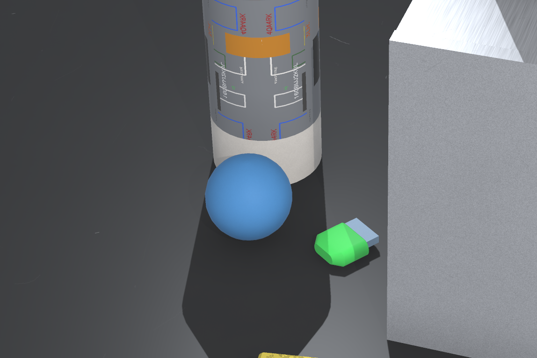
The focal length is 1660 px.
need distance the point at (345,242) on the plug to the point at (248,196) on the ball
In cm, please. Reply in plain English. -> Somewhere around 7 centimetres.
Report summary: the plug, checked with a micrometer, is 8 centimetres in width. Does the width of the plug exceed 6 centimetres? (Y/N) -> Y.
